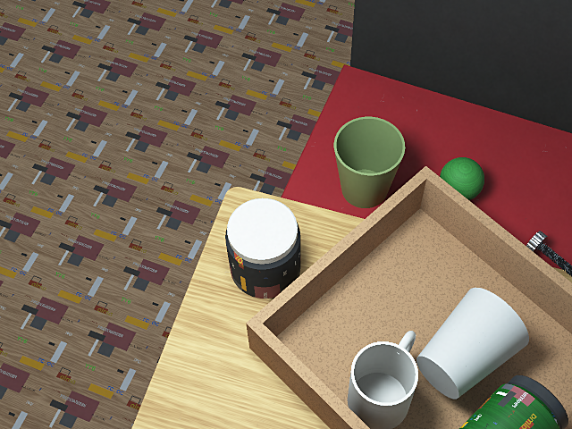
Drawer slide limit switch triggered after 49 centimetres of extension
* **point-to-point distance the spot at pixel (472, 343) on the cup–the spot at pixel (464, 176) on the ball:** 23.7 centimetres.
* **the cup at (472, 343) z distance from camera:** 97 centimetres.
